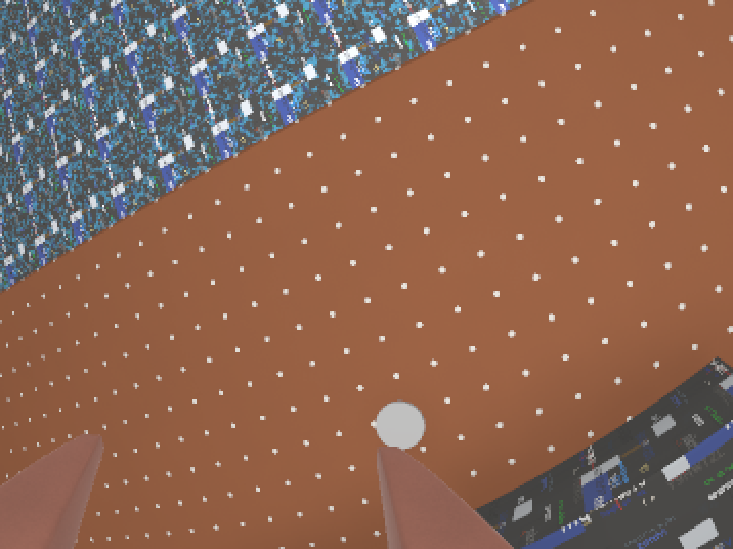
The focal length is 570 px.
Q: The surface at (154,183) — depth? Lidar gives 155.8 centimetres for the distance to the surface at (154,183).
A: 155.8 centimetres
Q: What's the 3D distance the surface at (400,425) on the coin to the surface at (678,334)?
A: 14.2 centimetres
